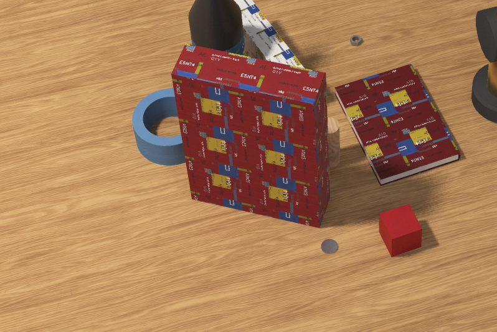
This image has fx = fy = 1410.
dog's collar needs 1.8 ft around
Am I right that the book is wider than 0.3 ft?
Yes
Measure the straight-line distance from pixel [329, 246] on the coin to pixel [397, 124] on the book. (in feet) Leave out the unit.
0.7
